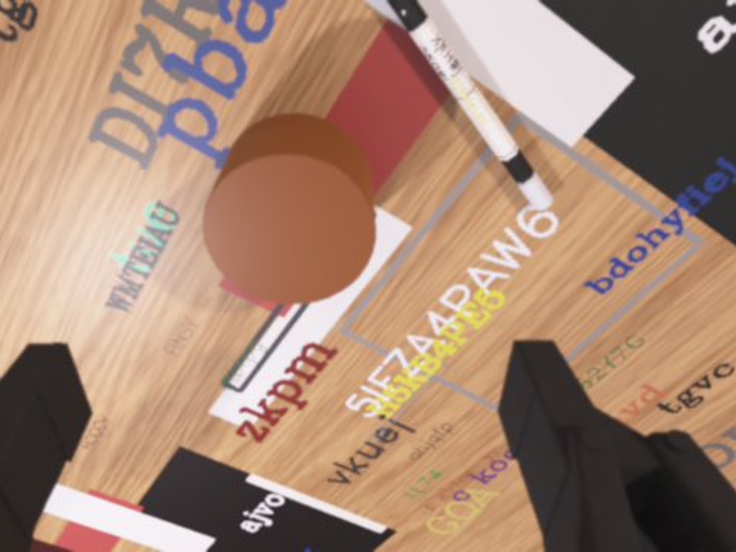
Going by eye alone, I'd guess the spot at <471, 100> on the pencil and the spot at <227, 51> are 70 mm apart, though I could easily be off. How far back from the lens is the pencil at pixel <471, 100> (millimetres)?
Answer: 197 mm
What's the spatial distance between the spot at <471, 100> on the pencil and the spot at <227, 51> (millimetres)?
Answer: 84 mm
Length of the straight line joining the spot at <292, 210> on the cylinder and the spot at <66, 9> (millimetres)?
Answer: 99 mm
